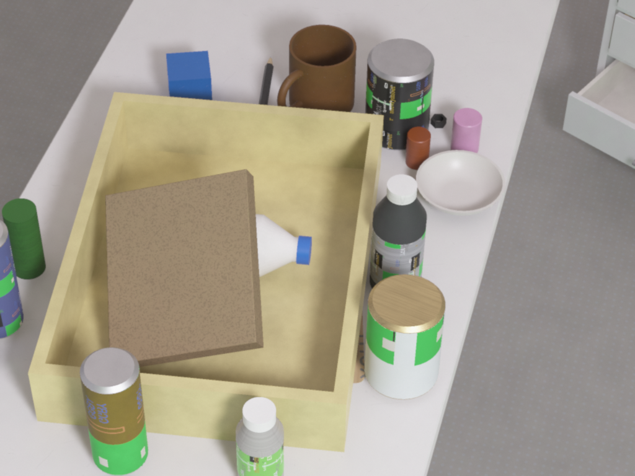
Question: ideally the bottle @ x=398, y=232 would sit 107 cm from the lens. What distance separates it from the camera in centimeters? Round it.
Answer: 159

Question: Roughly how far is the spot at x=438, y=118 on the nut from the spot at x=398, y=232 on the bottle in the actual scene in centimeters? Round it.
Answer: 30

